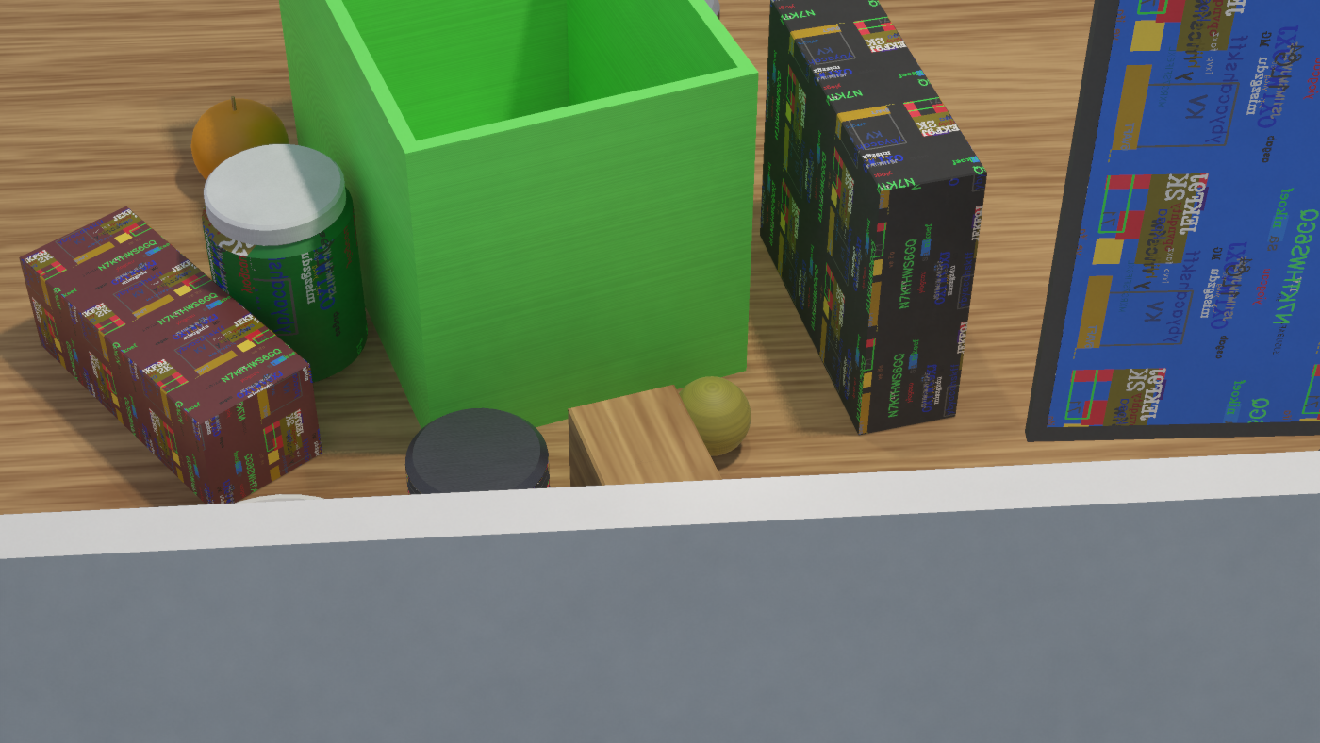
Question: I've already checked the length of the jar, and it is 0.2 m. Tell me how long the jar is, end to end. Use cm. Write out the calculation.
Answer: Actual size: about 20.0 cm (your figure)
So the length is 20.0 cm.
